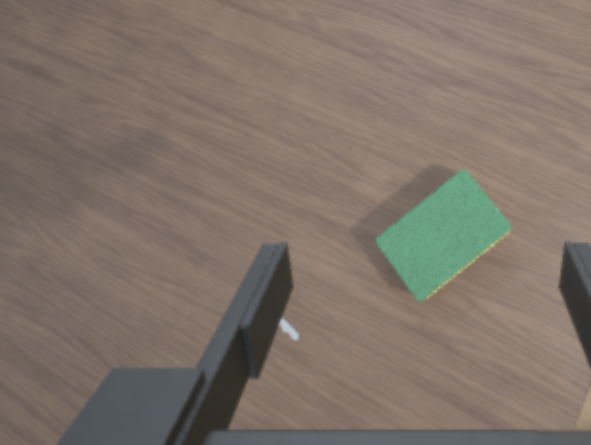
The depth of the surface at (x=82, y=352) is 559 millimetres.
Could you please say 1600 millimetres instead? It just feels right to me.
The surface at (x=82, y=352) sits 559 millimetres from the camera.
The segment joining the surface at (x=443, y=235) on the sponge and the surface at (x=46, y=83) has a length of 487 millimetres.
